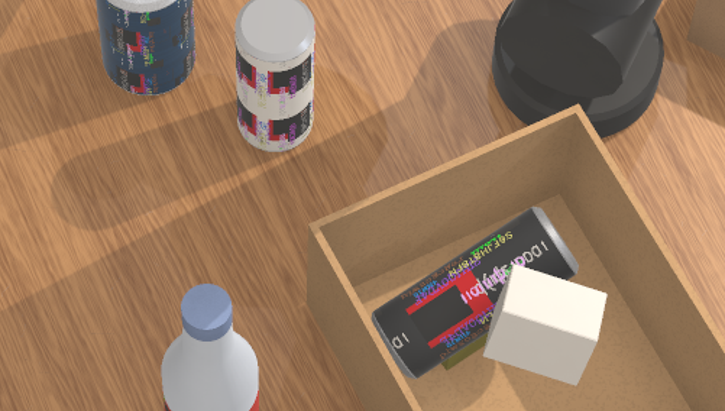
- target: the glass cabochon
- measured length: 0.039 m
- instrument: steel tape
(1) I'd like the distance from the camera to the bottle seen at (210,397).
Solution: 1.71 m
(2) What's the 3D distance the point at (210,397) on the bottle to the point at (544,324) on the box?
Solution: 0.22 m
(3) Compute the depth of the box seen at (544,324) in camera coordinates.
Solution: 1.75 m
